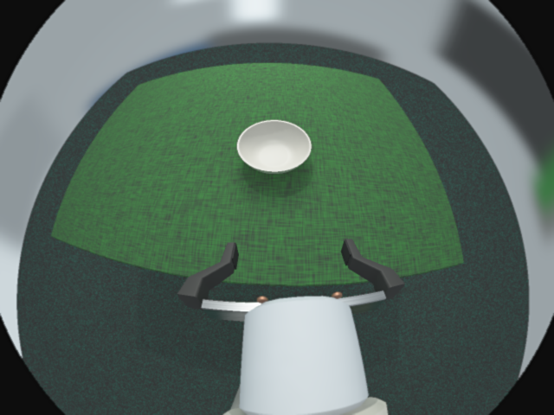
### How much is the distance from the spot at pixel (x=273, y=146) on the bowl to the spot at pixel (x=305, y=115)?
14.6 centimetres.

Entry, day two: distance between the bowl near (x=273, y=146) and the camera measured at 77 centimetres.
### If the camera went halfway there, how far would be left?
38.5 centimetres.

